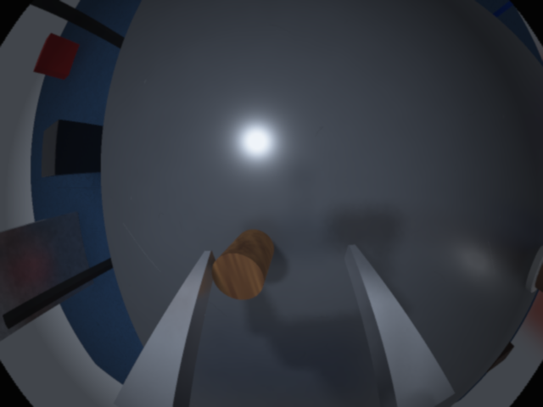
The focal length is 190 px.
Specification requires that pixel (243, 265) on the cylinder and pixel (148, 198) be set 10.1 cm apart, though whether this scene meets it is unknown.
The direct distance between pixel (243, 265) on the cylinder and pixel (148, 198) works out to 11.9 cm.
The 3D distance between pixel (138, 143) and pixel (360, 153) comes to 19.1 cm.
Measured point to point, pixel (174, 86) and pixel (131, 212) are 12.7 cm apart.
